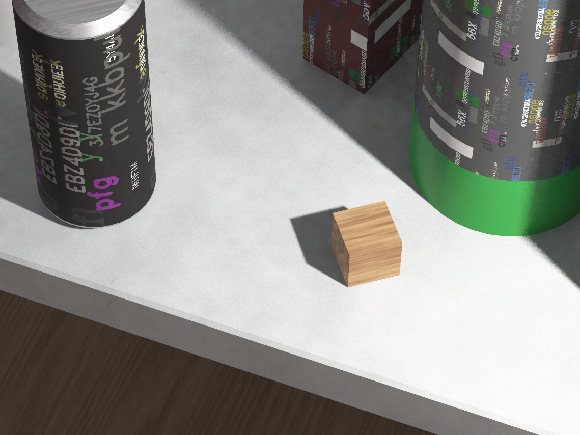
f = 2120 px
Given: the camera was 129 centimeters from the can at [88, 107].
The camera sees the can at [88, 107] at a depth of 129 centimeters.
